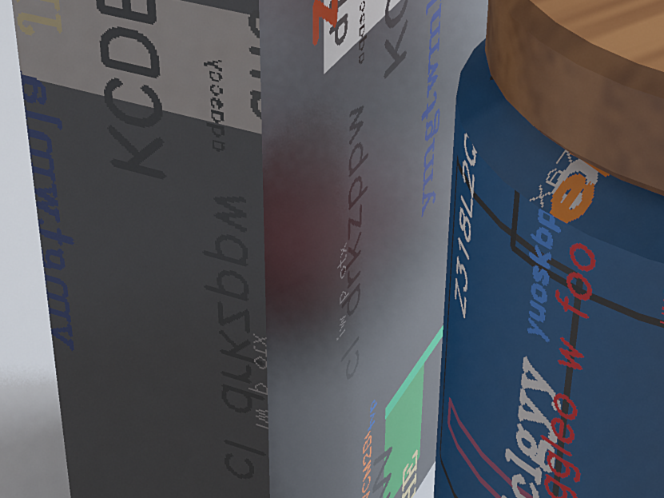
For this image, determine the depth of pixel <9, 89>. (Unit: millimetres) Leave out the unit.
482
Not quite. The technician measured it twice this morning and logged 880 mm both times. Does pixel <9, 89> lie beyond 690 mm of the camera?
yes
